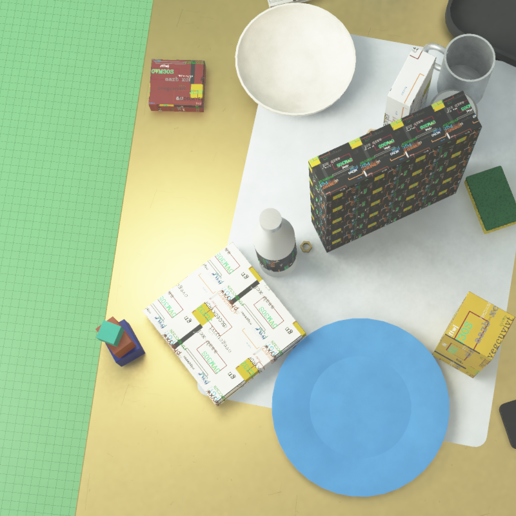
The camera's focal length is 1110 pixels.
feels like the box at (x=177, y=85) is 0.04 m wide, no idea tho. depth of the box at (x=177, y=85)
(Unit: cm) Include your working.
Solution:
Physical size ≈ 8.6 cm
Edges: (150, 84), (204, 86)
Apparent size = √((204 - 150)² + (86 - 84)²) = 54 px
Depth = focal length × physical size / apparent size = 1110 × 8.6 / 54 = 176.8 cm
